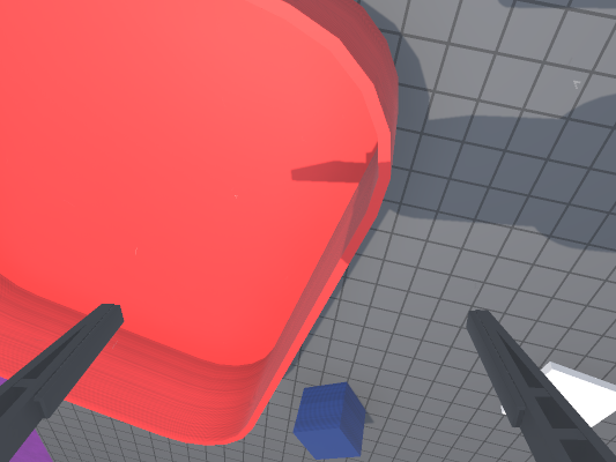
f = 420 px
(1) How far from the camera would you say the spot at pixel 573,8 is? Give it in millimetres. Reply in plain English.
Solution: 155 mm, roughly.
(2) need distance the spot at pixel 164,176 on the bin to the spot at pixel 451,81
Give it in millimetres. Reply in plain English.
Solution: Somewhere around 155 mm.
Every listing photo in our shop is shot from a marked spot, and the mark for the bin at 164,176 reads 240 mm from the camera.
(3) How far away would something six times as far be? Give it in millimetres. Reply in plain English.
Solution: It works out to 1440 mm.
